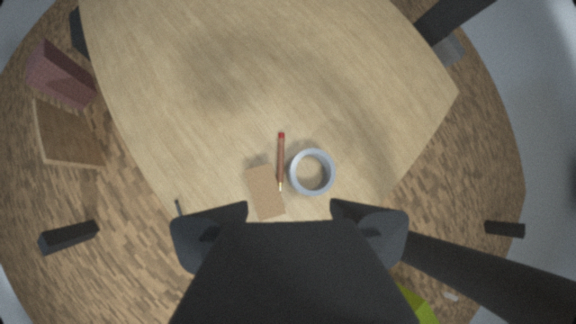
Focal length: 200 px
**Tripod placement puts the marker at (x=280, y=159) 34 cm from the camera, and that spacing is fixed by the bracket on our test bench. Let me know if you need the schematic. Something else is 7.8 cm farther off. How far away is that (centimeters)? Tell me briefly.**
That would be 41.8 cm.

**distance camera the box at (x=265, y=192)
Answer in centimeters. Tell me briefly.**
Depth: 30.8 cm.

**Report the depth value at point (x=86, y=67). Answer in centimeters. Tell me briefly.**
Depth: 86.4 cm.

